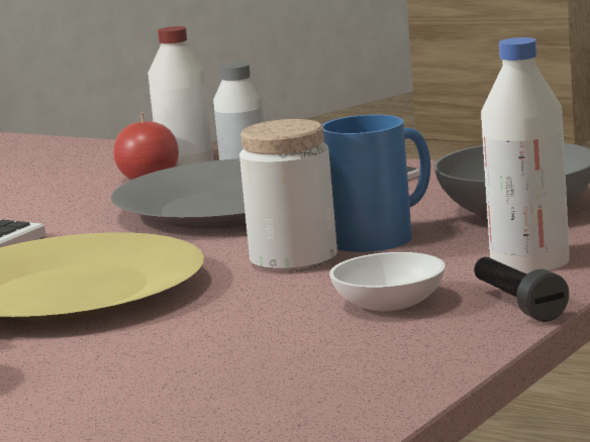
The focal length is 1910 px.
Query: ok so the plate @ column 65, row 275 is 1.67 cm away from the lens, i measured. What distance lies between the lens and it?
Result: About 1.67 m, going by the photo. Is 1.67 cm a typo?
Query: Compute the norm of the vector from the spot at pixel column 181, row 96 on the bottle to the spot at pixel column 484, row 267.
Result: about 0.58 m
